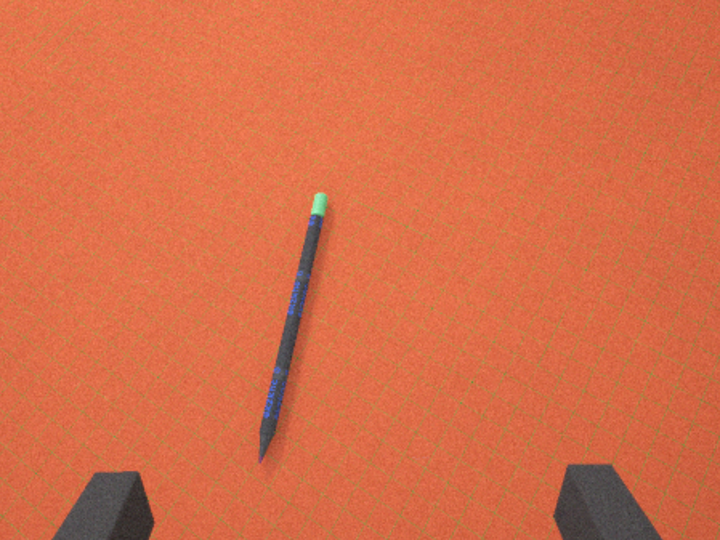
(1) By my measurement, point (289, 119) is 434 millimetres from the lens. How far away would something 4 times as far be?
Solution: 1736 millimetres
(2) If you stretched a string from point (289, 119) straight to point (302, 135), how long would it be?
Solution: approximately 21 millimetres
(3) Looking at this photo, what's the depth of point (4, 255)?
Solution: approximately 410 millimetres
